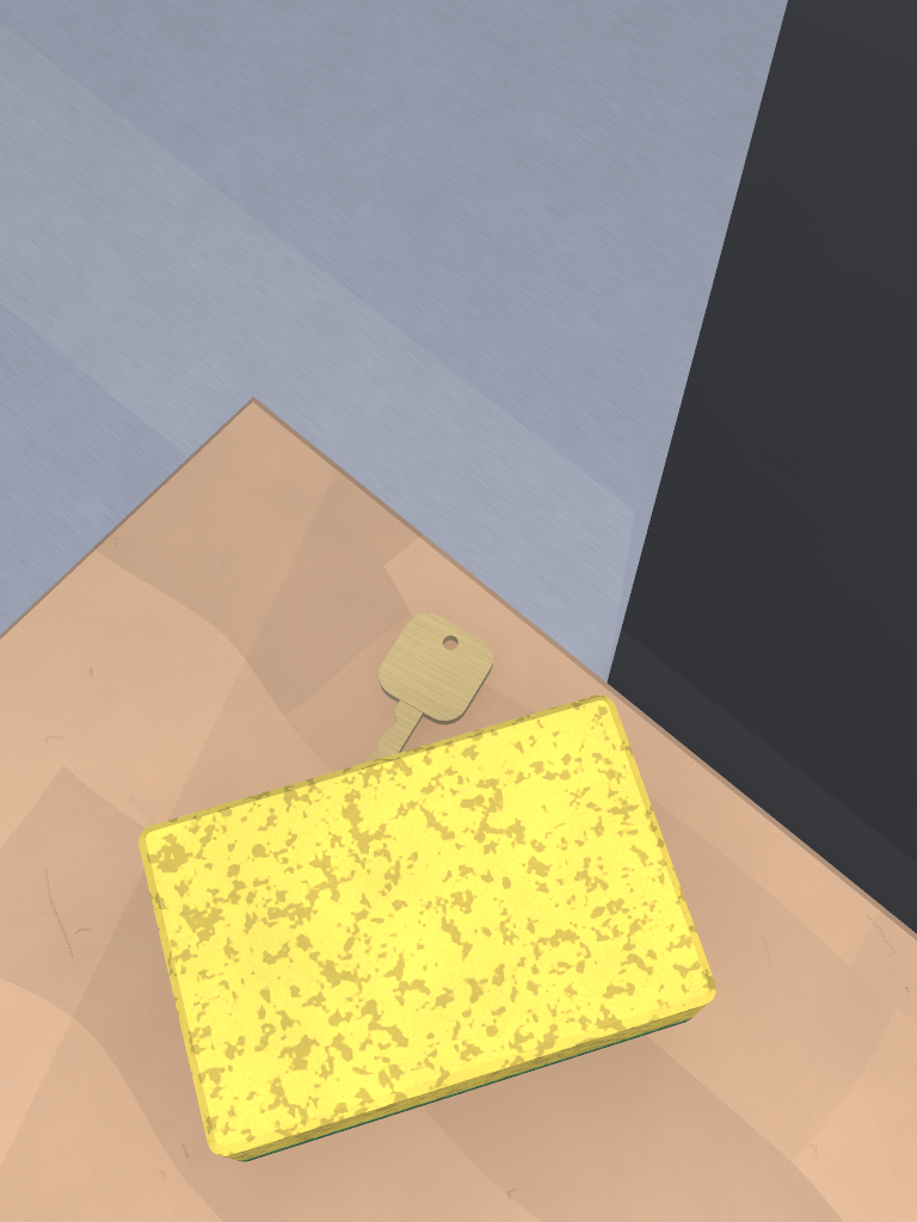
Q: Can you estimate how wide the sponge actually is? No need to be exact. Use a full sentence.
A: Width-wise, the sponge comes in at 0.08 metres.
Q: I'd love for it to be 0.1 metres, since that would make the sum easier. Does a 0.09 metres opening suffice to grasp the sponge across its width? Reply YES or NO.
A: YES.
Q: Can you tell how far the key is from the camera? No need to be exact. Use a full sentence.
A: Seen from the camera, the key lies at a depth of 0.39 metres.
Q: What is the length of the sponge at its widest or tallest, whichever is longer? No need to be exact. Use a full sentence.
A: Along its longest axis, the sponge measures 0.11 metres.
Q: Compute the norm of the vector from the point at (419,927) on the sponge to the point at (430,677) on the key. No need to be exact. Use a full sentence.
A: Going straight from the point at (419,927) on the sponge to the point at (430,677) on the key covers 0.08 metres.
